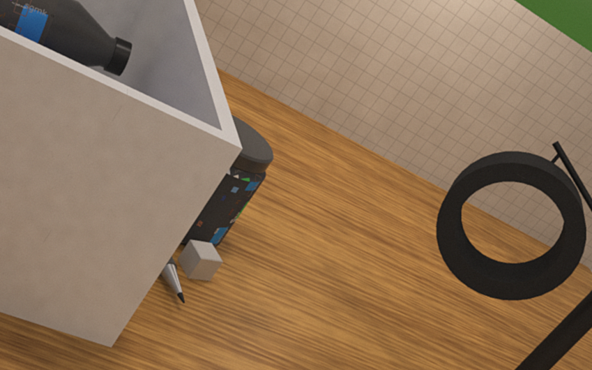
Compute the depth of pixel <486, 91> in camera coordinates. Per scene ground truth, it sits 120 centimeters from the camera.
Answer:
120 centimeters
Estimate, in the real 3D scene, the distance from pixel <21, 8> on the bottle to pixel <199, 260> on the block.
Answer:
about 23.1 centimeters
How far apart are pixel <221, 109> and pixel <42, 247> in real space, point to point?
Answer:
about 13.3 centimeters
